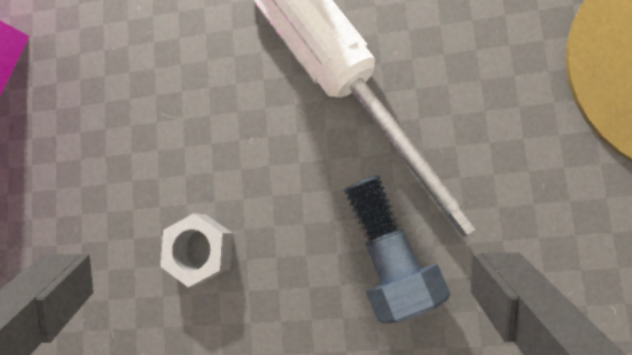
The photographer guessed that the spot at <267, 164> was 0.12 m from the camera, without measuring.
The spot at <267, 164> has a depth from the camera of 0.22 m.
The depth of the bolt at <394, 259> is 0.19 m.
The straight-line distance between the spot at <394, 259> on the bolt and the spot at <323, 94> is 0.08 m.
